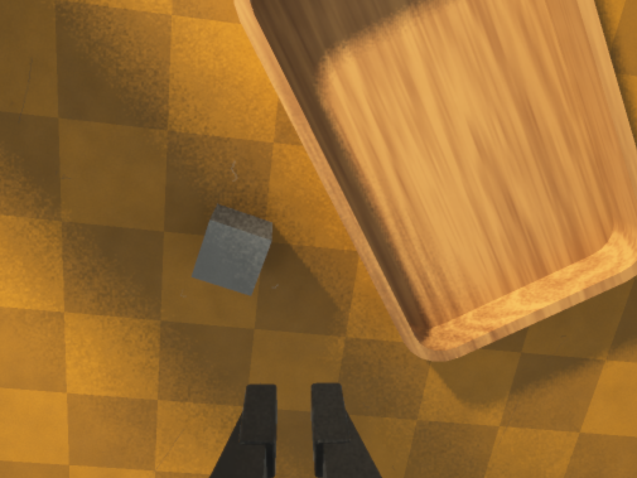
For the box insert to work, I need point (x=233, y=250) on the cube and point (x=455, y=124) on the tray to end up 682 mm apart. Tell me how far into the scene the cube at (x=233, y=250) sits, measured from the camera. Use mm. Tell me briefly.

212 mm from the camera.

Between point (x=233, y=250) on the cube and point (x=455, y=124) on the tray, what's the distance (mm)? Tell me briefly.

114 mm

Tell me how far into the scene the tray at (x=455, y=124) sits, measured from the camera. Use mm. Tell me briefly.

It's 227 mm away.

